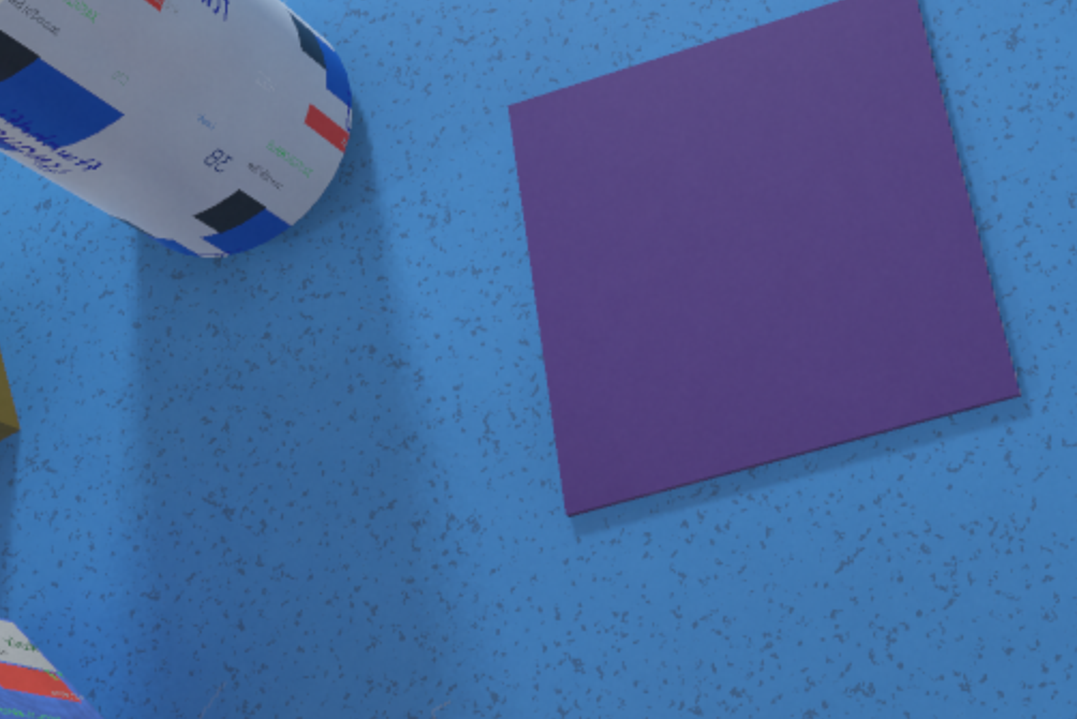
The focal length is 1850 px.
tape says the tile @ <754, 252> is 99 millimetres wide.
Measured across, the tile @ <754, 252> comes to 99 millimetres.
